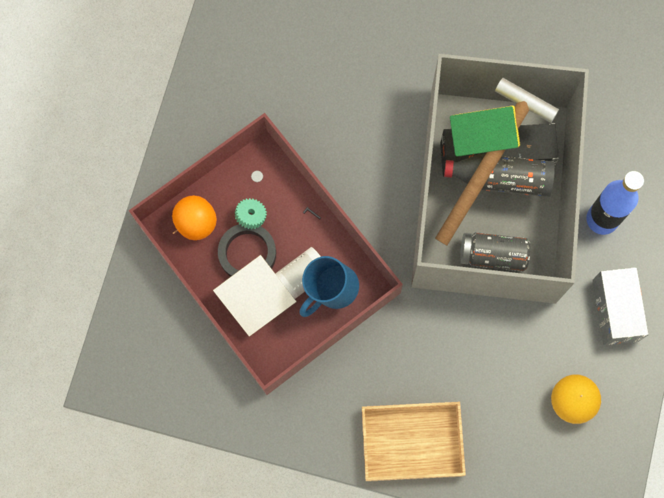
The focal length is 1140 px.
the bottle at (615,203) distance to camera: 1.92 m.
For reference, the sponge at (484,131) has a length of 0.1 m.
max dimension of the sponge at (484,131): 0.1 m.
